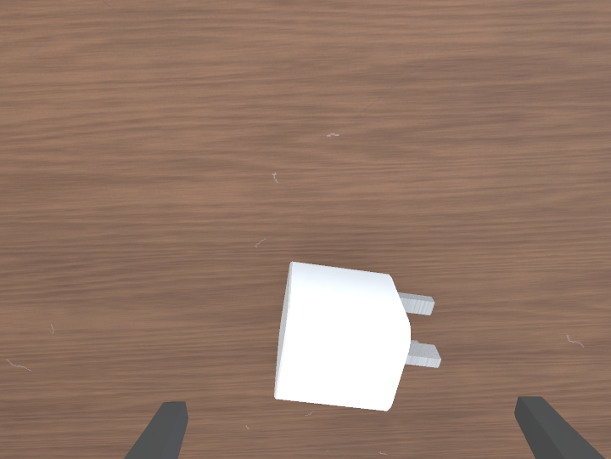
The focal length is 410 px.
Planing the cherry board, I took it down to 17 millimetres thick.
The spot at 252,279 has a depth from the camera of 173 millimetres.
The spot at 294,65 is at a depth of 141 millimetres.
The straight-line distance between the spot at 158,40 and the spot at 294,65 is 46 millimetres.
